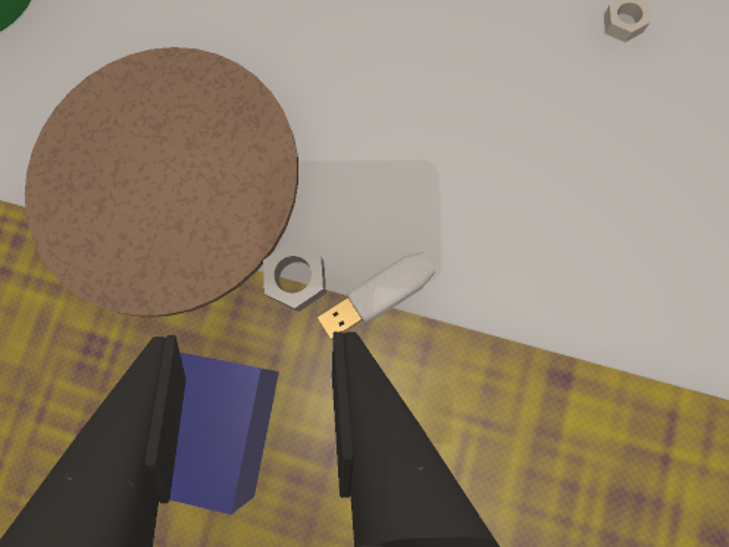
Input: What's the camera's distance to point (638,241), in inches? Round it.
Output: 8
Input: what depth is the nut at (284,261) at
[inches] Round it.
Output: 8
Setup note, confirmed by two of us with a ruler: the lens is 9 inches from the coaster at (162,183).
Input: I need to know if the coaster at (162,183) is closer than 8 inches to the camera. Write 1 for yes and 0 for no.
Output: 0
